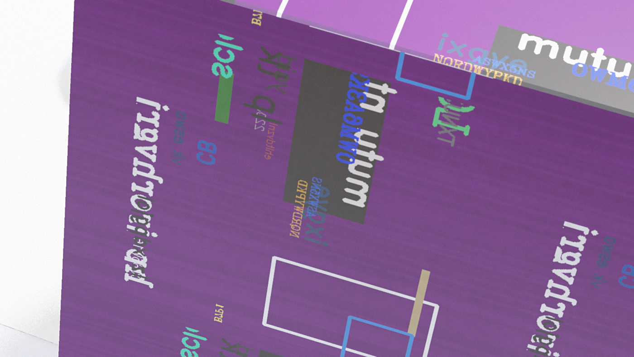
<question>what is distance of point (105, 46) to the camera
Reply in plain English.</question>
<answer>That's 54.7 cm.</answer>
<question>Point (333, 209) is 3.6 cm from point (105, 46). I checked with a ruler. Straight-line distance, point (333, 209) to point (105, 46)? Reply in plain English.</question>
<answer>3.6 cm</answer>
